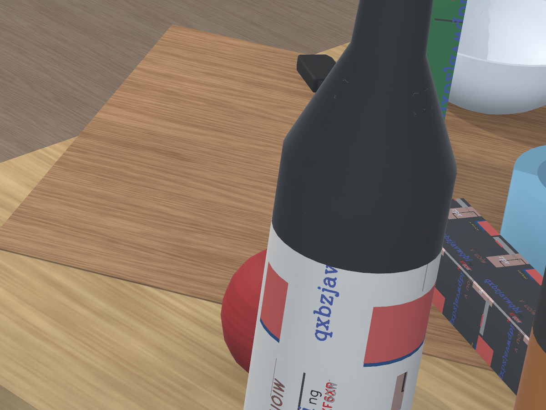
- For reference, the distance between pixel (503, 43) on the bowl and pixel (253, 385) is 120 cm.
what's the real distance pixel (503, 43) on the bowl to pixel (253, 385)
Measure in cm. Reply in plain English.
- That's given as 120 cm.
